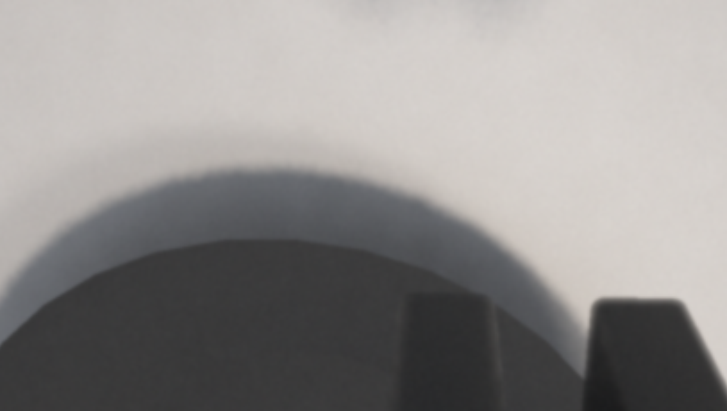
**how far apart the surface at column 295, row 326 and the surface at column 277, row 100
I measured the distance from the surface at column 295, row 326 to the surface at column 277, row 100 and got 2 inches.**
2 inches.

